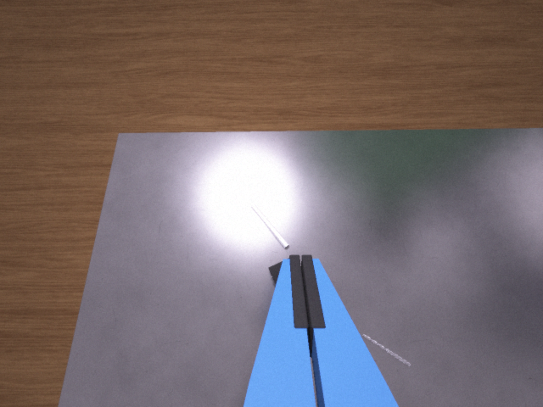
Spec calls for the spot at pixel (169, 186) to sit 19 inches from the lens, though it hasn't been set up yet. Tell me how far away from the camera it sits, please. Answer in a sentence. It's 15.5 inches away.
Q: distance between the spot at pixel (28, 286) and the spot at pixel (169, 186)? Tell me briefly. Roughly 56.1 inches.
